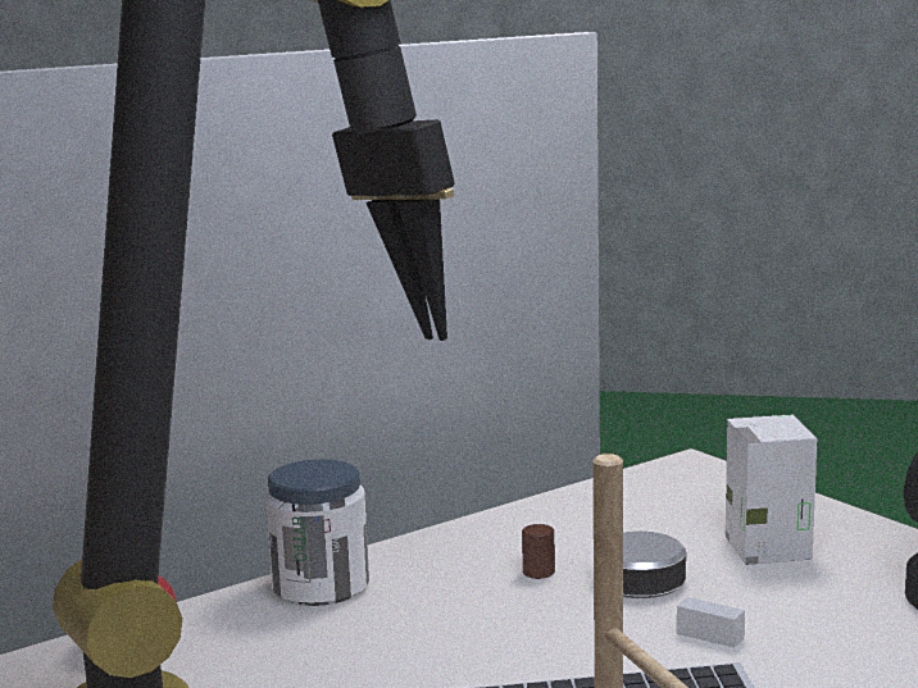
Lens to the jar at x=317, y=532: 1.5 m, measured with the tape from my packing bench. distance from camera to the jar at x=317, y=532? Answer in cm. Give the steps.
Depth ≈ 150.0 cm (your figure)
No estimate is needed, so the answer is 150.0 cm.
